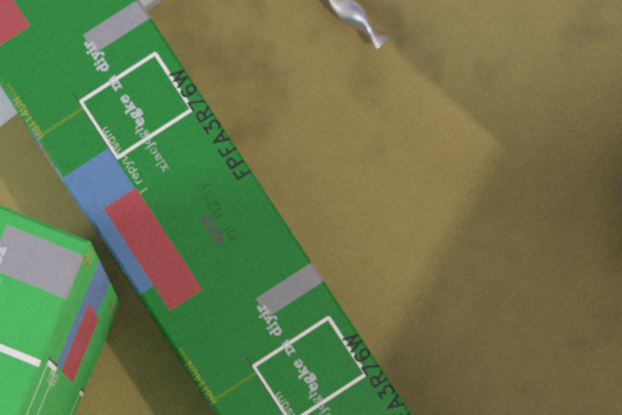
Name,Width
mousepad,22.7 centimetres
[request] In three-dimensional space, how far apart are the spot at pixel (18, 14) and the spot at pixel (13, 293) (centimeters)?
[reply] 17.4
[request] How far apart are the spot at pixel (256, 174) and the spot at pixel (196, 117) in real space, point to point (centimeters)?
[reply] 4.2
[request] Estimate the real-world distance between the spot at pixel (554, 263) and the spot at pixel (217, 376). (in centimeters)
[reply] 10.7
